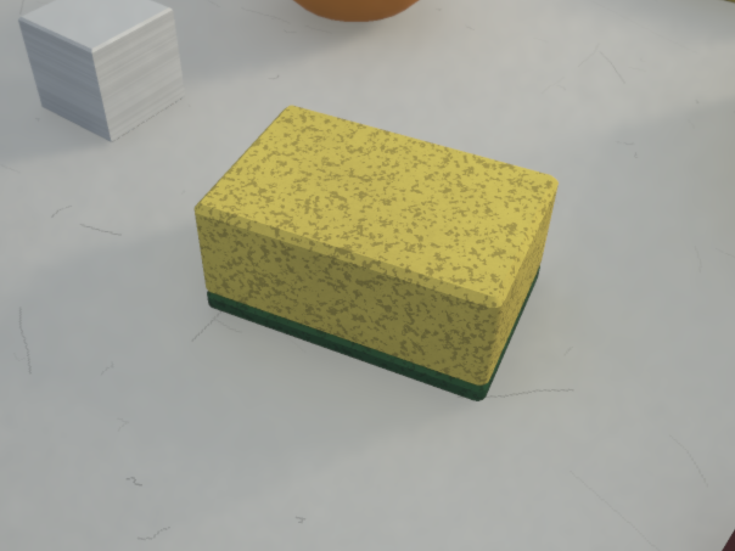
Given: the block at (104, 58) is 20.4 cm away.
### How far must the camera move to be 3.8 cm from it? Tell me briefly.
That would be 16.6 cm.

